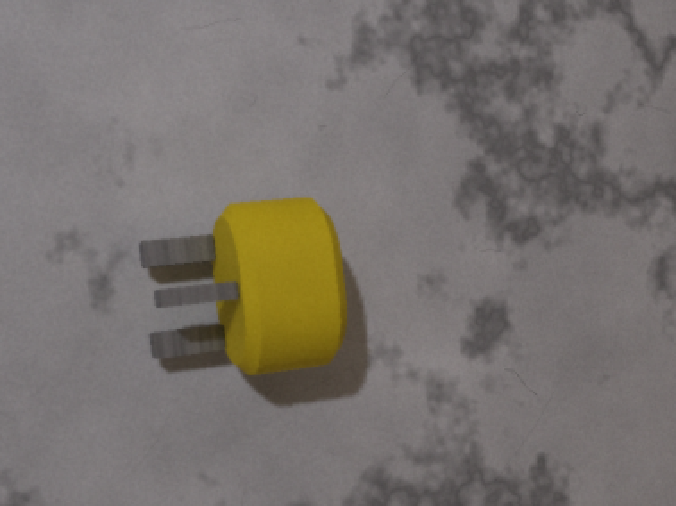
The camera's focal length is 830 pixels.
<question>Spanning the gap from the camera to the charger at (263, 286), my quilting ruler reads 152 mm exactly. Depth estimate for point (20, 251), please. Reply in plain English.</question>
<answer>Along the camera's viewing axis, point (20, 251) is 164 mm out.</answer>
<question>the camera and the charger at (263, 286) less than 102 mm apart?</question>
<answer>No.</answer>
